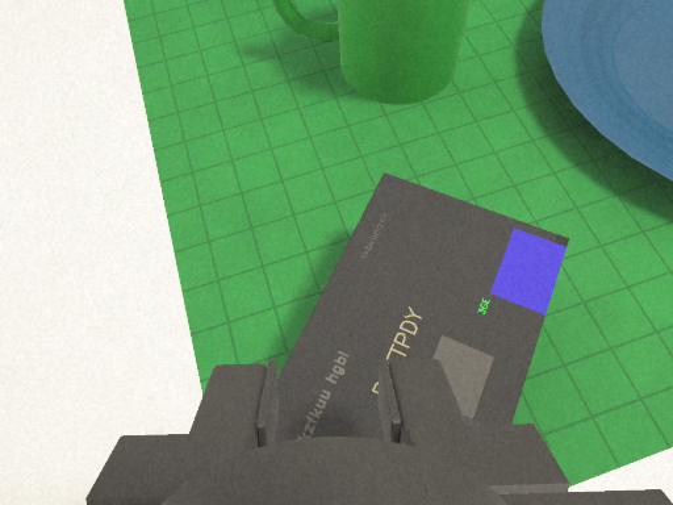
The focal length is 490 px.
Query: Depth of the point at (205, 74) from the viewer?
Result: 30.3 cm
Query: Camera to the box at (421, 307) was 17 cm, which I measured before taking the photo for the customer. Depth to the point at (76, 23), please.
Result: 32.1 cm
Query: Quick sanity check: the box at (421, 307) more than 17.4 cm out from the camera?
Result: no
